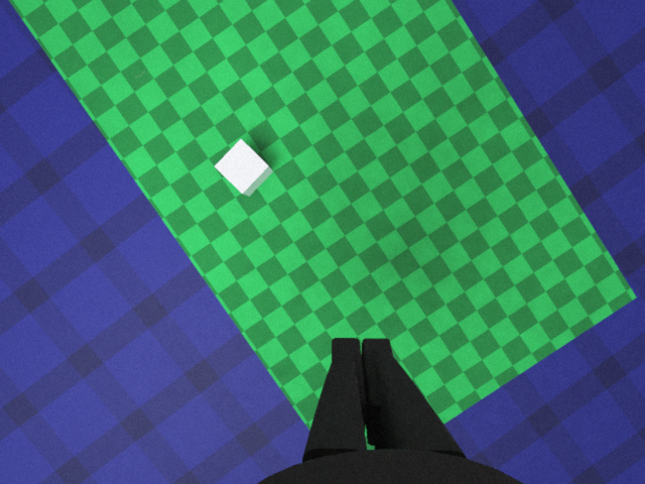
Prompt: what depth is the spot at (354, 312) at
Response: 22.6 centimetres

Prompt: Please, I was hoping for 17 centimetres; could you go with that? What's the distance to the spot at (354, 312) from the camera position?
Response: 22.6 centimetres

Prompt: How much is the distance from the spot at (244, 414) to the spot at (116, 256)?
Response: 12.7 centimetres

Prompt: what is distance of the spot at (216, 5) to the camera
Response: 21.5 centimetres

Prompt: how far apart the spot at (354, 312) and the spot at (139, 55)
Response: 20.3 centimetres

